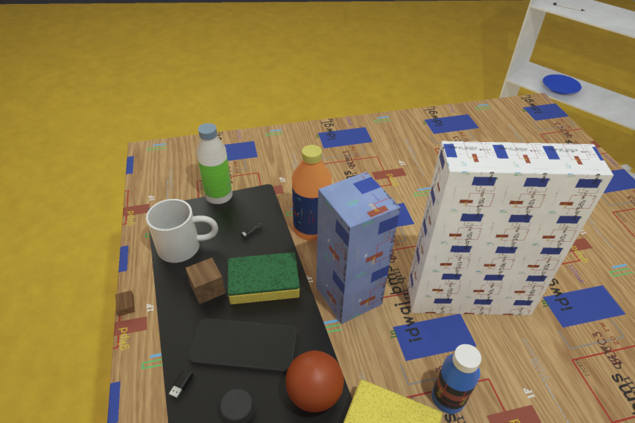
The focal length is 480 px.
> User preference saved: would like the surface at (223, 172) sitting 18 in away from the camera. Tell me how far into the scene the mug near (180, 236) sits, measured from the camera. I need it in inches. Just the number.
29.9
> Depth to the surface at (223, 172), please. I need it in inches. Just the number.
33.5
